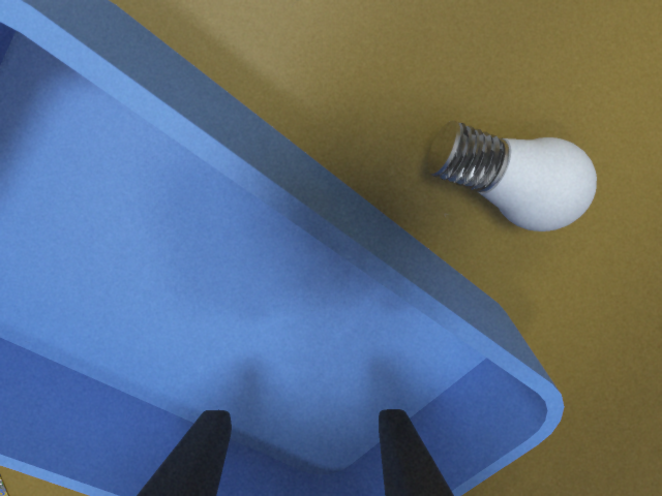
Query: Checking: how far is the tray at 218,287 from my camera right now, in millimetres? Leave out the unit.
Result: 156
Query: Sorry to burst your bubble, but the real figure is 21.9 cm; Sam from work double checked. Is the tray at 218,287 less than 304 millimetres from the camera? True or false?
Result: True
